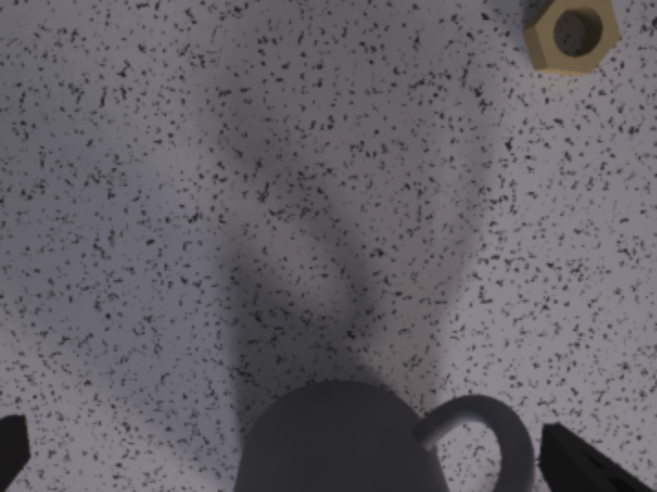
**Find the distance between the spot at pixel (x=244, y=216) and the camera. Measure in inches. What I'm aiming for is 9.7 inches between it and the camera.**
Roughly 8.7 inches from the viewpoint.

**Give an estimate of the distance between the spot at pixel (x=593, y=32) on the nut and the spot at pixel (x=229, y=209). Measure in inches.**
I get 5.7 inches.

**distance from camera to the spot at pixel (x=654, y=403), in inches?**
The spot at pixel (x=654, y=403) sits about 9.6 inches away.

